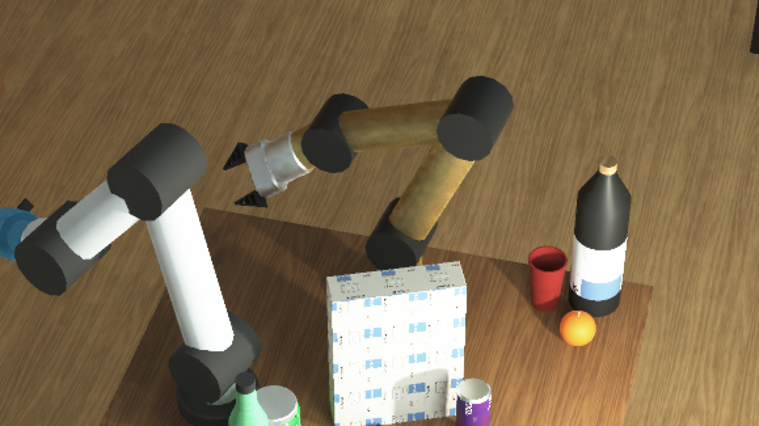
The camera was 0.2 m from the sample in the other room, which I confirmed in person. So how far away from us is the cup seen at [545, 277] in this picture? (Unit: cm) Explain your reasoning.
True span ≈ 11.0 cm
Edge pixels: (547, 247), (547, 311)
Apparent span = 311 - 247 = 64 px
Focal length ≈ 1990 px
Depth = focal length * true span / apparent span = 1990 * 11.0 / 64 = 342.0 cm
